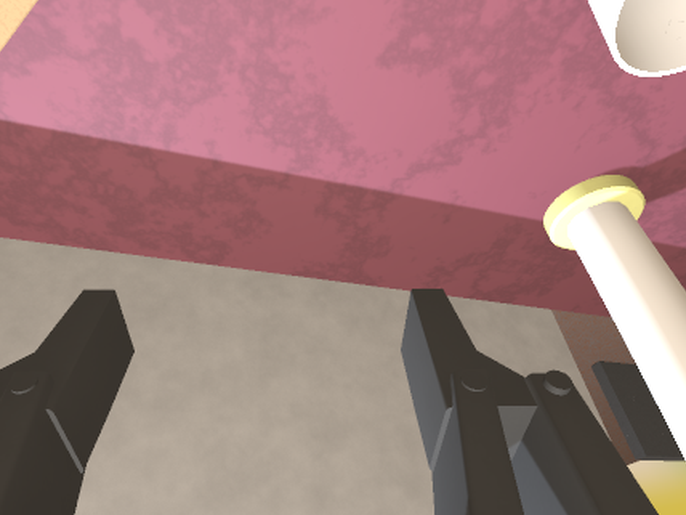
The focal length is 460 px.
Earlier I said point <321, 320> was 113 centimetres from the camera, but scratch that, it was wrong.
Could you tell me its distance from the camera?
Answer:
78.8 centimetres
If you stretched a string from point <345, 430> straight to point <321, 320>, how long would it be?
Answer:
19.4 centimetres
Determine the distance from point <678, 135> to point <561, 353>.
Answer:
58.2 centimetres
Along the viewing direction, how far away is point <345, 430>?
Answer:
67 centimetres
